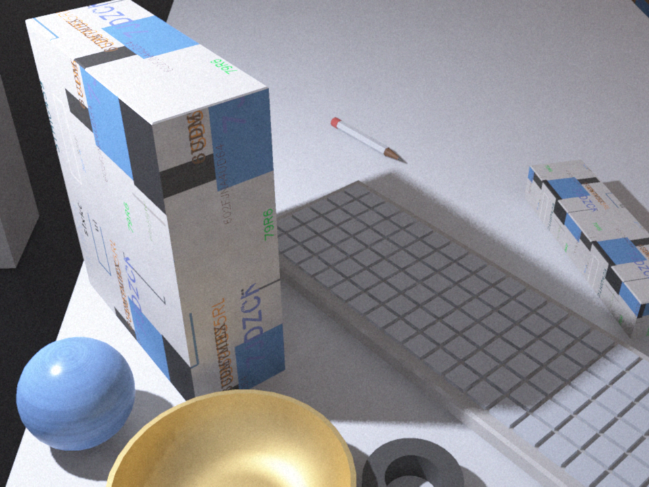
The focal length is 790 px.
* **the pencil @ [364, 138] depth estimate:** 77.4 cm.
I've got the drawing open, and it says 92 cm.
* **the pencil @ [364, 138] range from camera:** 92 cm.
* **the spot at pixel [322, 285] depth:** 69.3 cm.
